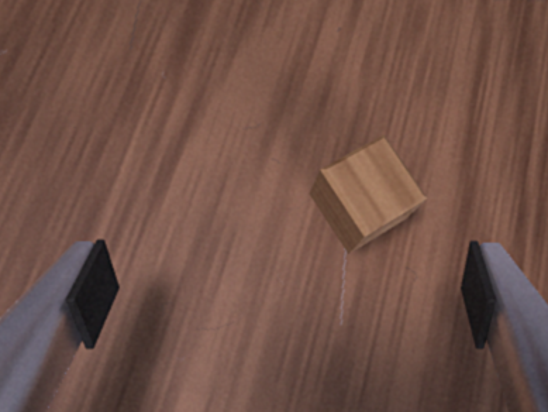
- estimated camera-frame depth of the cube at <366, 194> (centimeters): 17.4
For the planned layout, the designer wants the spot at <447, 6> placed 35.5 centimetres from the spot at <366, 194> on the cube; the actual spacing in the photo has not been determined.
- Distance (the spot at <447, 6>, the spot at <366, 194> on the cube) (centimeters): 10.5
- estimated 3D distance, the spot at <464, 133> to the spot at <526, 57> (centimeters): 4.7
